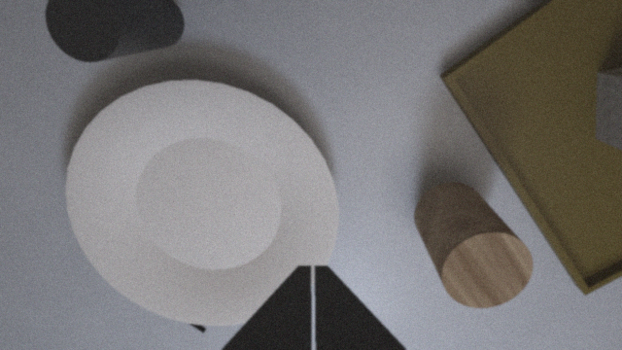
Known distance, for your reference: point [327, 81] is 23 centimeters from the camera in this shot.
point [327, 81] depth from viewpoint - 23 centimeters.
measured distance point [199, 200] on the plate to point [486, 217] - 17 centimeters.
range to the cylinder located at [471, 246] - 20 centimeters.
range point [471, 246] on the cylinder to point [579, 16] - 13 centimeters.
